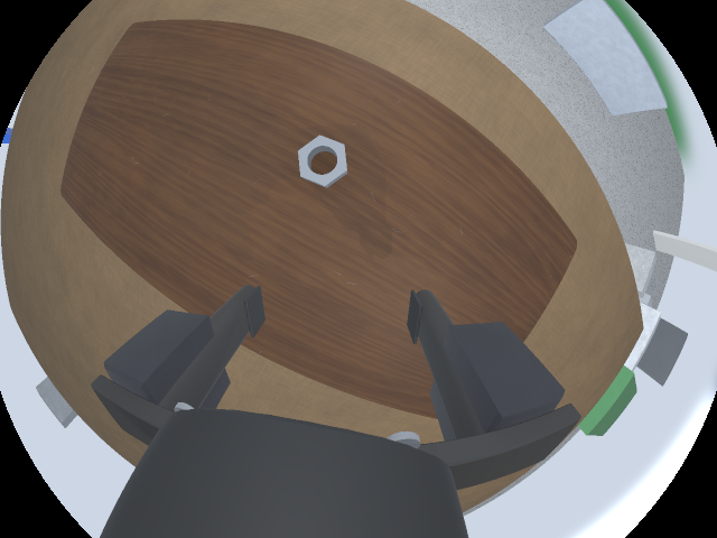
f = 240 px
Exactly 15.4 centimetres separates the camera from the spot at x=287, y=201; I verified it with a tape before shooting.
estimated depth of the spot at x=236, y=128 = 13.6 centimetres
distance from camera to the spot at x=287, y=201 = 15.4 centimetres
